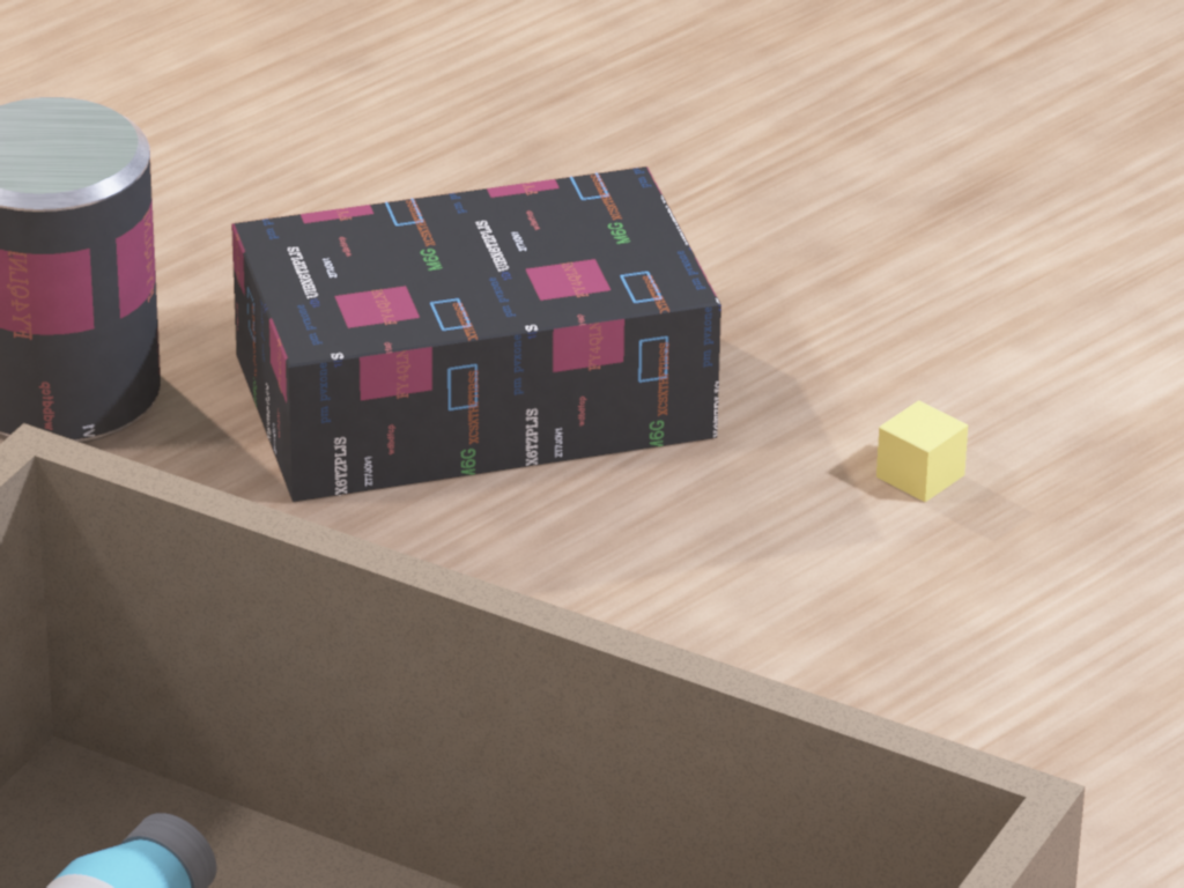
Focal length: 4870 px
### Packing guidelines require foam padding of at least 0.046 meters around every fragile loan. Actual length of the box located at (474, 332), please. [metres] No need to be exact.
0.2 meters.

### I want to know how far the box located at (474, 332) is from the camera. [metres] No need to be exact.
1.7 meters.

